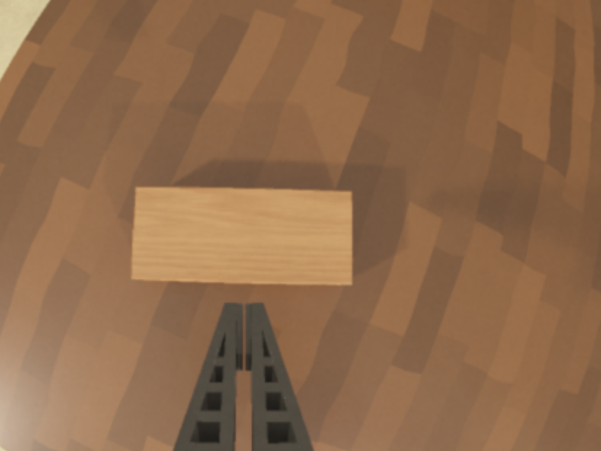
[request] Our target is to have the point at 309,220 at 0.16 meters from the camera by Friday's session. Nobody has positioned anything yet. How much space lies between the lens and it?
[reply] Approx. 0.182 meters.
